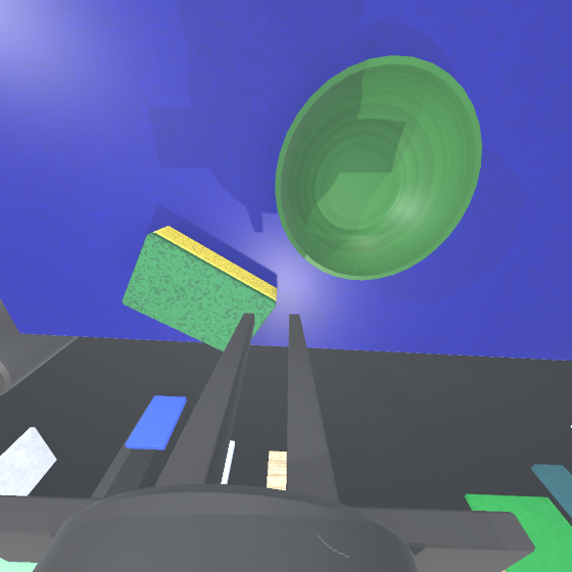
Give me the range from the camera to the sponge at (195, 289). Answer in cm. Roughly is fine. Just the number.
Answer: 17
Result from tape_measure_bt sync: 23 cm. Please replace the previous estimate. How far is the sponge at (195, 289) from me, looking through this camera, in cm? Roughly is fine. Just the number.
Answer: 23
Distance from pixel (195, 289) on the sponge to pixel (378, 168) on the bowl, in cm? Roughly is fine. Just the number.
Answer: 21
